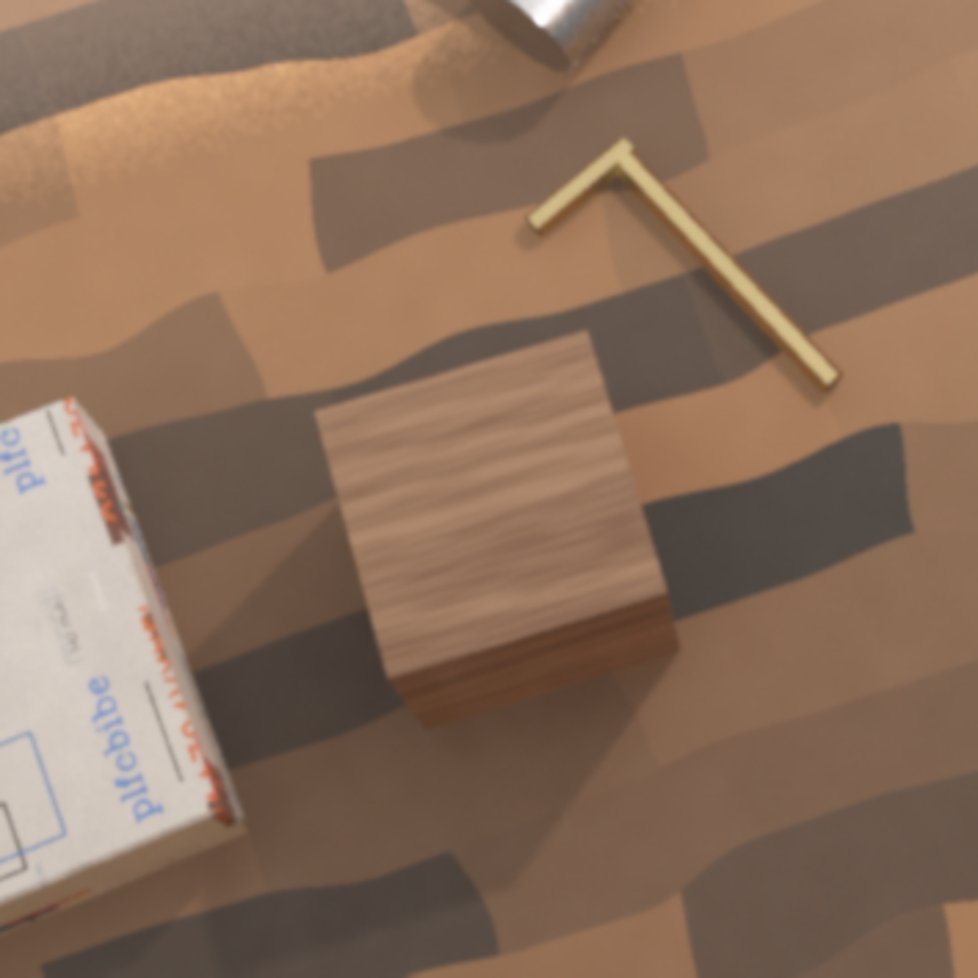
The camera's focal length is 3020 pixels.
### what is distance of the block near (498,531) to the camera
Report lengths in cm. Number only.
52.7

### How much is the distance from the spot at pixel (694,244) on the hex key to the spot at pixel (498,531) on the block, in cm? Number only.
8.8

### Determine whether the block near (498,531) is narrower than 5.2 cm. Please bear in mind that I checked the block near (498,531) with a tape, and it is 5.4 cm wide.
No.

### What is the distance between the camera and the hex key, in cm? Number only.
64.1

